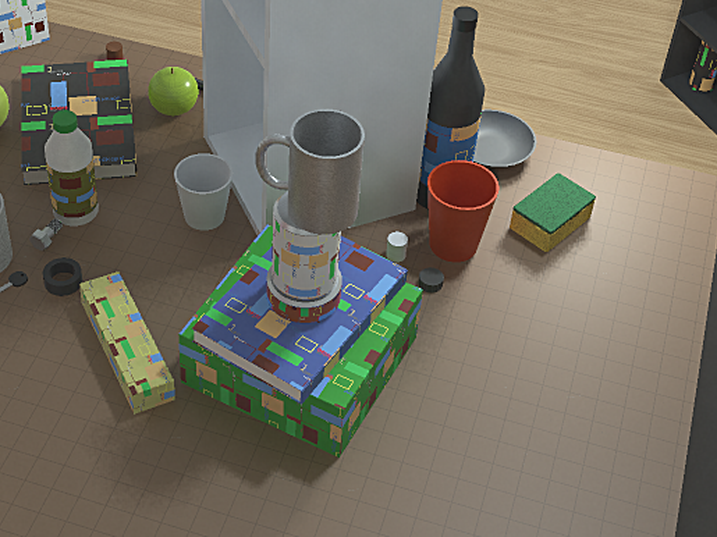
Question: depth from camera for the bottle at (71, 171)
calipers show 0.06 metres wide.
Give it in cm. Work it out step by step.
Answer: Real size ≈ 6.0 cm (given)
Endpoints: (47, 170), (92, 164)
Apparent size = √((92 - 47)² + (170 - 164)²) = 45 px
Focal length ≈ 1350 px
Depth = focal length · real size / apparent size = 1350 · 6.0 / 45 = 180.0 cm
